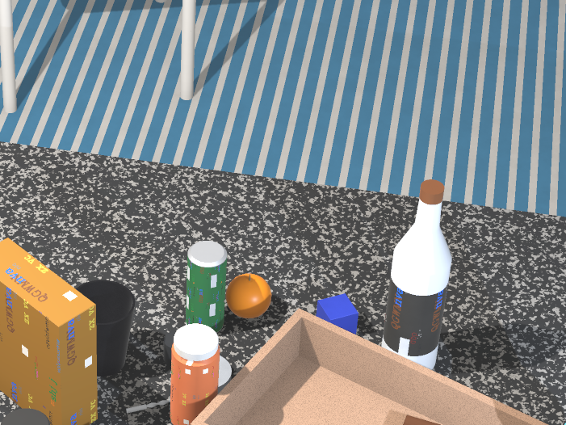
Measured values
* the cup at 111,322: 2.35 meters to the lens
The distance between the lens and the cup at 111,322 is 2.35 meters.
